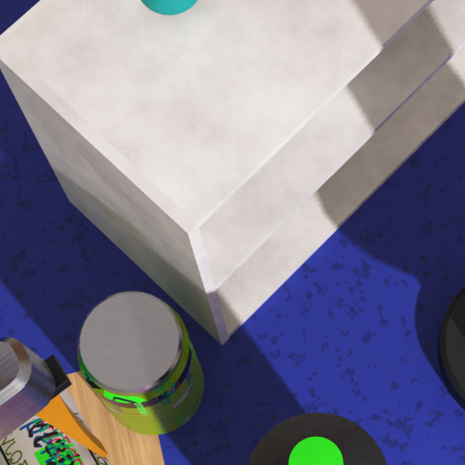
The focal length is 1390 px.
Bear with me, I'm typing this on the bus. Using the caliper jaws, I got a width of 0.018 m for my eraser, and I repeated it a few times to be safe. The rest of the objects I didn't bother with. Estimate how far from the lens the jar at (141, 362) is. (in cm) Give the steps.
Actual span ≈ 7.6 cm
Endpoints: (88, 384), (191, 343)
Span in pixels = √((191 - 88)² + (384 - 343)²) = 111 px
Distance = focal length × actual span / span in pixels = 1390 × 7.6 / 111 = 95.2 cm
